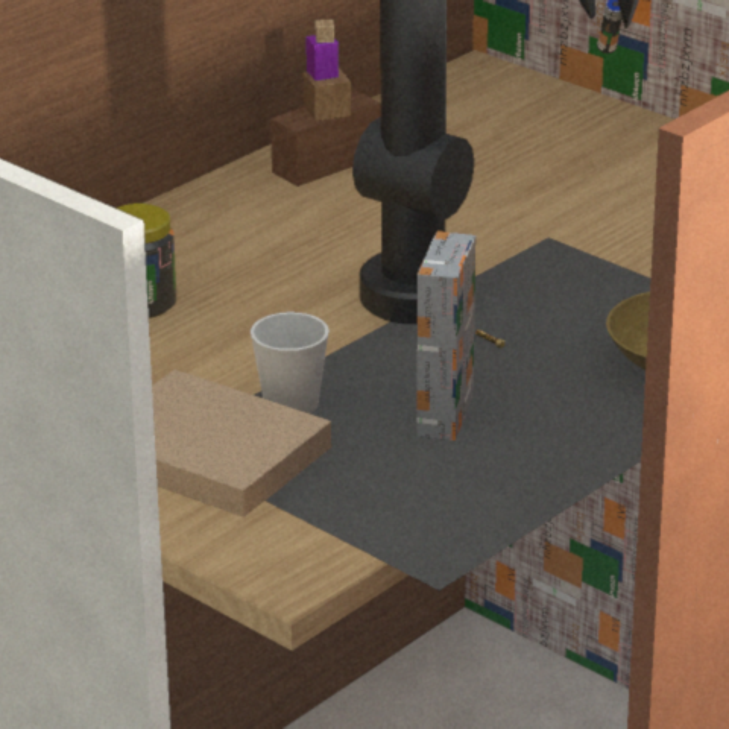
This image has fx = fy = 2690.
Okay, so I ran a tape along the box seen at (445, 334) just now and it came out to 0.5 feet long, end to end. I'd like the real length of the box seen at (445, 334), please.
0.5 feet
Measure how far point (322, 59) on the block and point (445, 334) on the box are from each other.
1.5 feet
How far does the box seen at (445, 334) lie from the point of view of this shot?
6.4 feet
